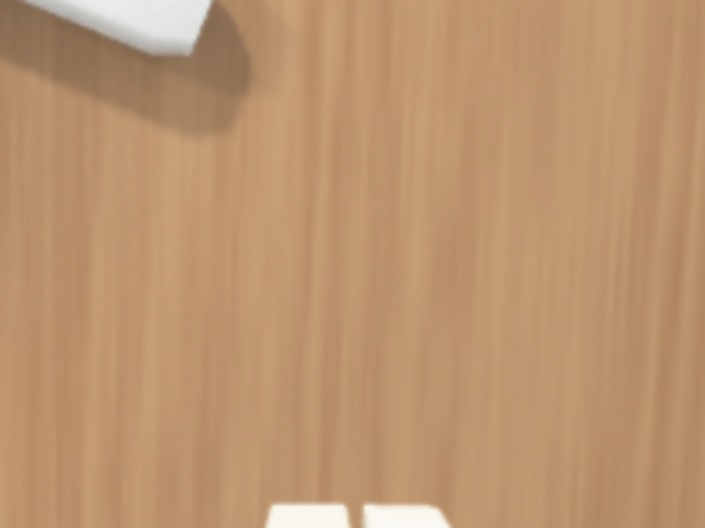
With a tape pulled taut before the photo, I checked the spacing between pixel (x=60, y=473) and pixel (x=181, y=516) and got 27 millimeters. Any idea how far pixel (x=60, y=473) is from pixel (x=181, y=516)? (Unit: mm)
27 millimeters
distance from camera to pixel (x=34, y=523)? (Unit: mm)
approx. 298 millimeters
